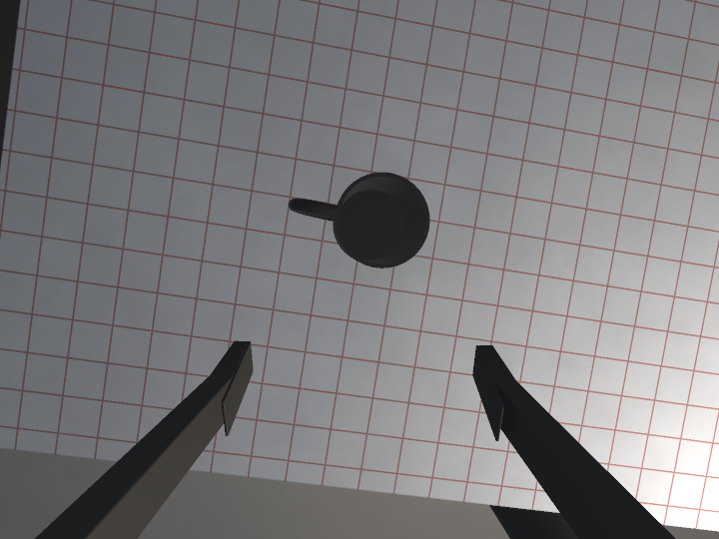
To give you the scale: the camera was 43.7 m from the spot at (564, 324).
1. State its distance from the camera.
It looks closer to 43.7 centimeters, so I'd double-check that 43.7 m.
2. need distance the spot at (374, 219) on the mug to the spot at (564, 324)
Roughly 20.4 centimeters
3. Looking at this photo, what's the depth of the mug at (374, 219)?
Roughly 41.4 centimeters
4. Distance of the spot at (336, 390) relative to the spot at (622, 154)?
Roughly 34.3 centimeters
